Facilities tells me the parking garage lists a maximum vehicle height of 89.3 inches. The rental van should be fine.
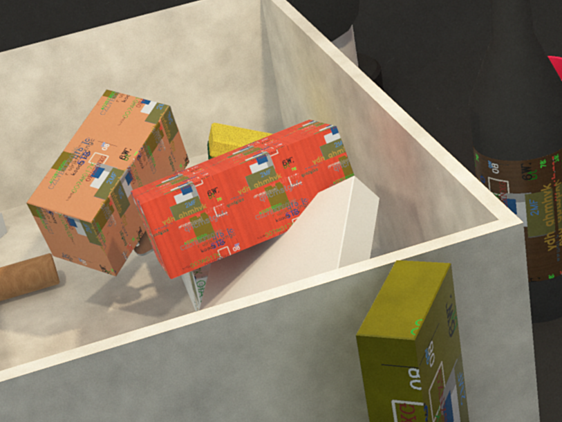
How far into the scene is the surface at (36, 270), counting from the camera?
I'd estimate 49.8 inches.
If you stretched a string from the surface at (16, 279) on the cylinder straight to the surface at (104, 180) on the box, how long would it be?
Around 7 inches, point to point.
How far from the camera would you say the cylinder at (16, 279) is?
The depth is 49.6 inches.
